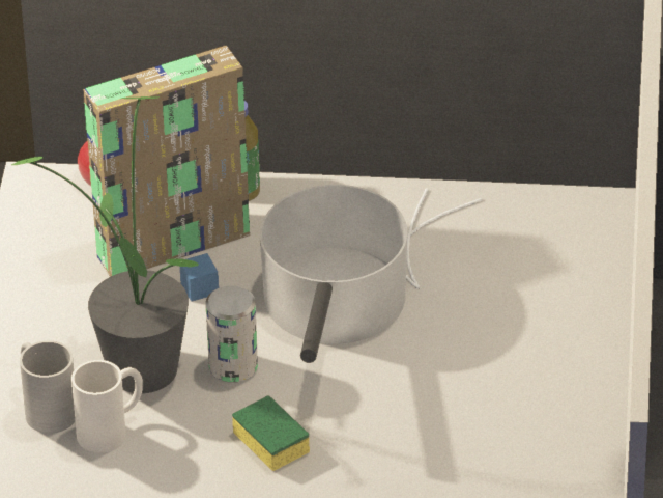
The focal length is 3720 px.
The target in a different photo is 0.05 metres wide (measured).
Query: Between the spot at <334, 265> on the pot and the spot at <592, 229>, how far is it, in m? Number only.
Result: 0.37
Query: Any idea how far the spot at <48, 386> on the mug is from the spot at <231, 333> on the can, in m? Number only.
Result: 0.25
